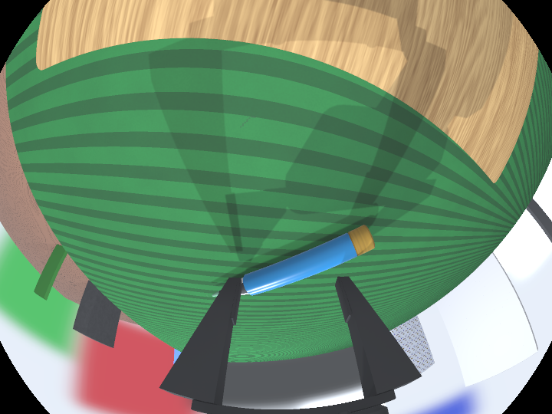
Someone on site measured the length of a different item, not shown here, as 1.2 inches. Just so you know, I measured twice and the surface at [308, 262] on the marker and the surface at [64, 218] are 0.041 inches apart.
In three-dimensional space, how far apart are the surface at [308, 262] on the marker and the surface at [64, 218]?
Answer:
0.041 inches can't be right. It looks like about 8.1 inches.
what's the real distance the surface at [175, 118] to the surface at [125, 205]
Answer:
around 2.6 inches
